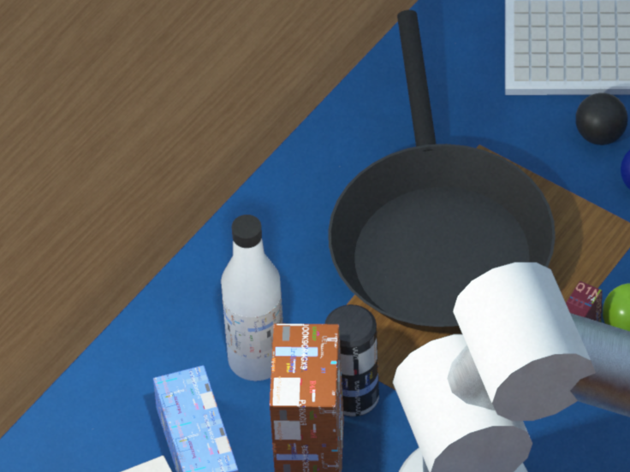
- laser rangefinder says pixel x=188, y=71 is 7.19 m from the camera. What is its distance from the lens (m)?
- 7.19 m
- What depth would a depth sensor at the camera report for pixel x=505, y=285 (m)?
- ~5.39 m
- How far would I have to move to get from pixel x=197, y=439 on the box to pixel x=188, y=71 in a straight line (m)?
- ~1.61 m
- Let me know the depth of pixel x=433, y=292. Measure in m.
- ~5.88 m
